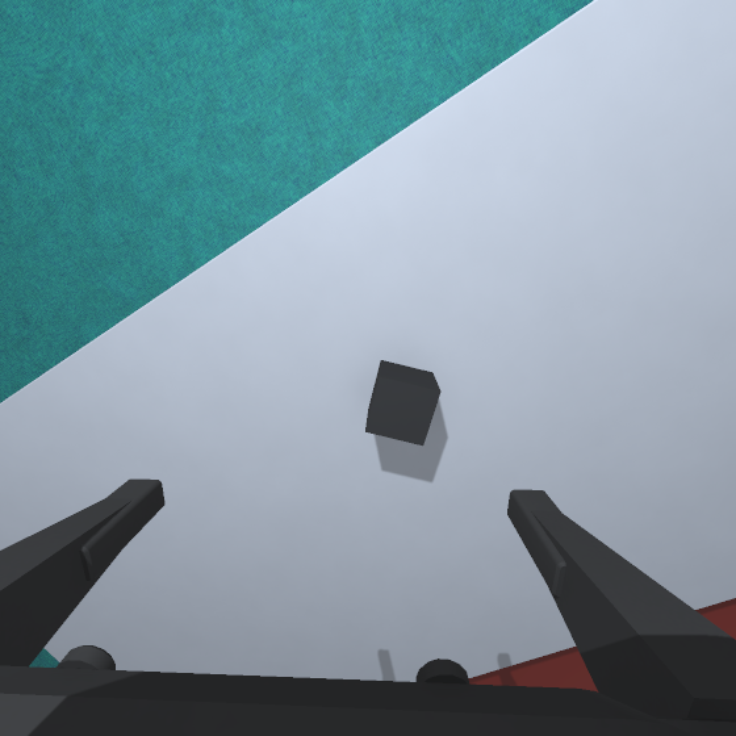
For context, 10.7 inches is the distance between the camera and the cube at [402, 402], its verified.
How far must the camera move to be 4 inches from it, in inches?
6.7 inches

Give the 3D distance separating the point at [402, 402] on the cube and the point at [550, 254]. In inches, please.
roughly 7 inches

